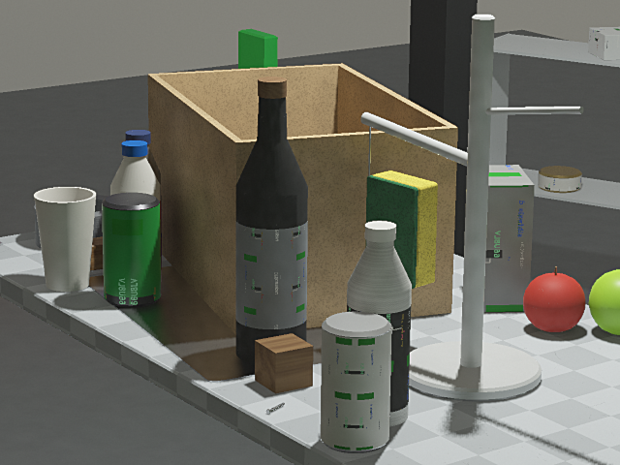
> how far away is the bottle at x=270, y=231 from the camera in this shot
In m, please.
1.95 m
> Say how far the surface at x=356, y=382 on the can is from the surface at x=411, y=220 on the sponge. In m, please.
0.29 m
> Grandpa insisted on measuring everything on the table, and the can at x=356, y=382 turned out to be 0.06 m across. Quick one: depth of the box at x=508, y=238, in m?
2 m
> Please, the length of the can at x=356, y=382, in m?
0.12 m
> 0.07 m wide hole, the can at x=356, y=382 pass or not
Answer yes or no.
yes
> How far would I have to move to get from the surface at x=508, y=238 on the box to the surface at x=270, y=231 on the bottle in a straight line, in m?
0.31 m
